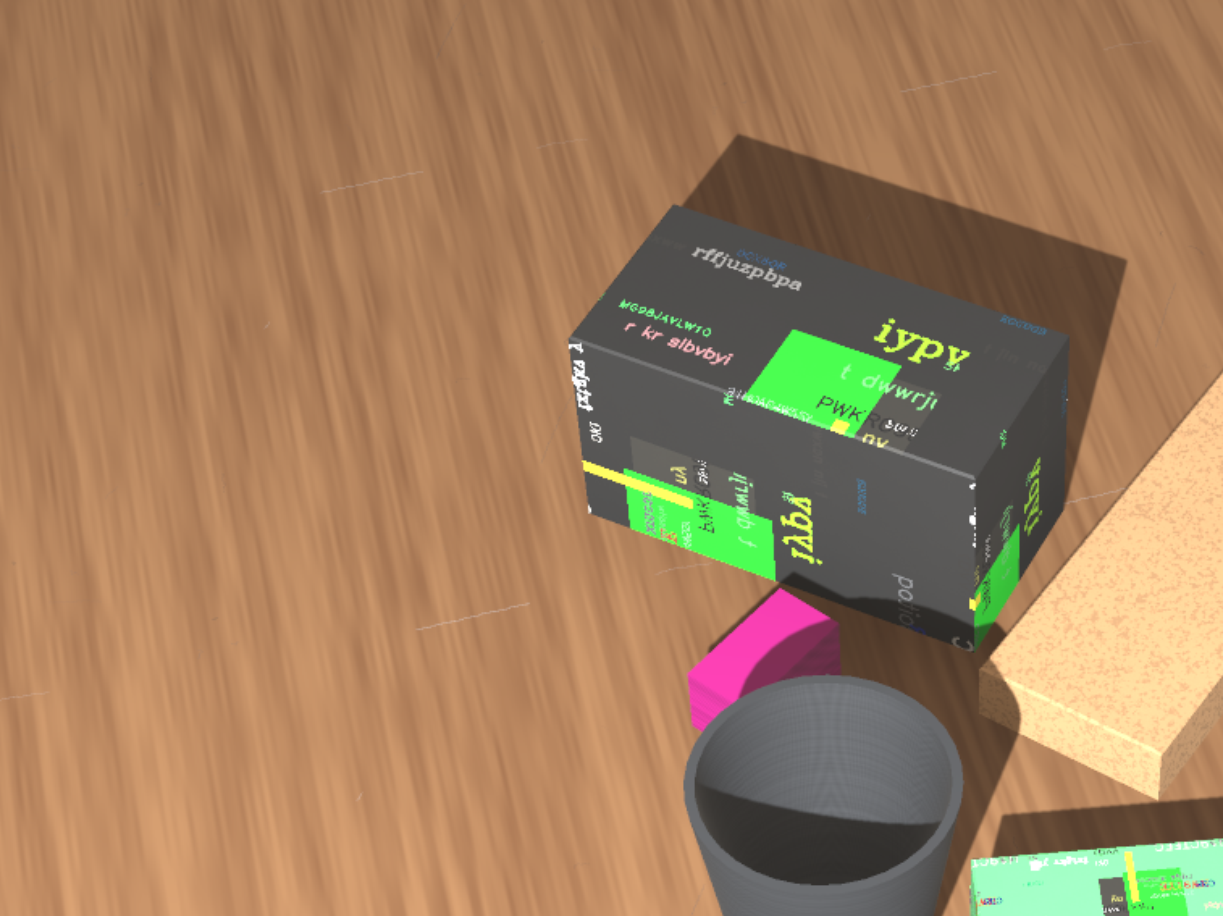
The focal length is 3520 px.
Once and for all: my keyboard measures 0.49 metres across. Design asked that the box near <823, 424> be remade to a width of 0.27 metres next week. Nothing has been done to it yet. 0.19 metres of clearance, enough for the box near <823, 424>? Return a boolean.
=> True
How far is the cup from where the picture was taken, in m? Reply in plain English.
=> Approximately 1.02 metres.
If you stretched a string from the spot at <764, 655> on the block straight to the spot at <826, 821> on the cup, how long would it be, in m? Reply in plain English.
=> It comes to 0.07 metres.
